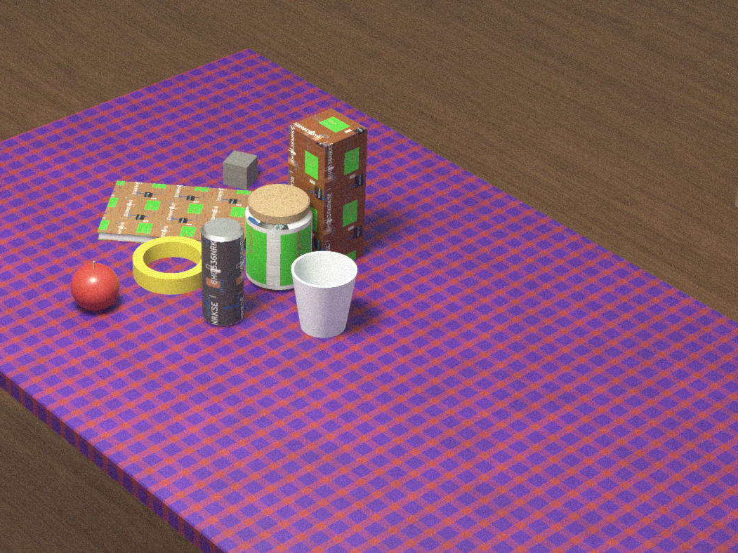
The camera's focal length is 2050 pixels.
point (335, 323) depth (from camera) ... 8.4 feet.
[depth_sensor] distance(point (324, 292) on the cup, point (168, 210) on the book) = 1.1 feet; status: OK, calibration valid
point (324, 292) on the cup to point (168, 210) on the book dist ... 1.1 feet.
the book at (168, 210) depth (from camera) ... 8.5 feet.
